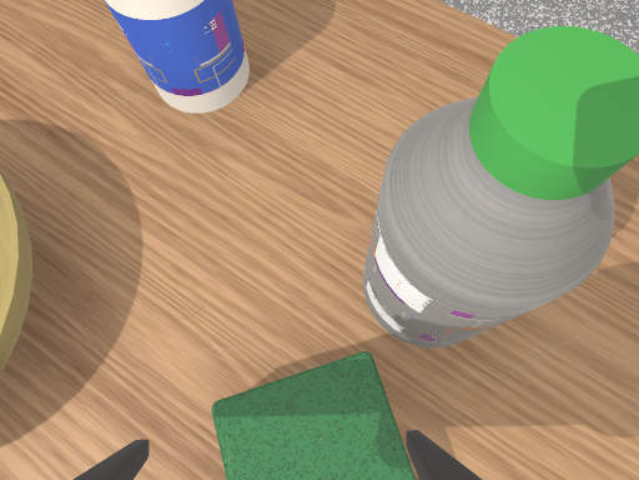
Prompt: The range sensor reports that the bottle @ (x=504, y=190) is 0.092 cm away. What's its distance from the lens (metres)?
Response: 0.092 cm can't be right. It looks like about 0.092m.

